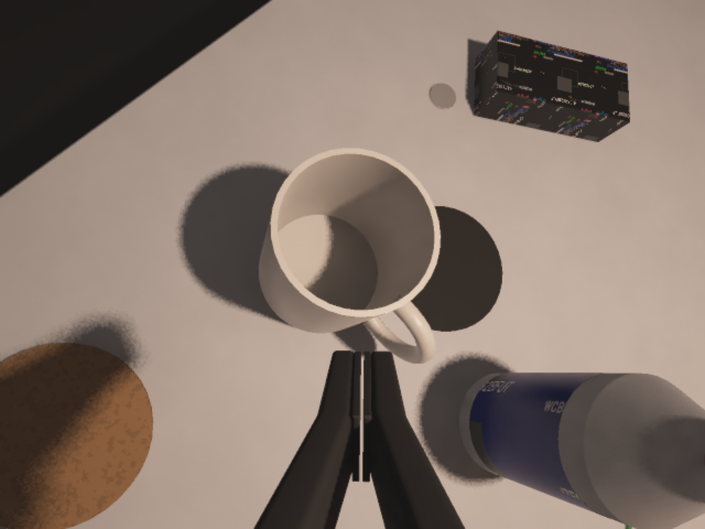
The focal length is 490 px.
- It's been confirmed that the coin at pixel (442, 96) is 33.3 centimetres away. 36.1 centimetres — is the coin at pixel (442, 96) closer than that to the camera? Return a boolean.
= True
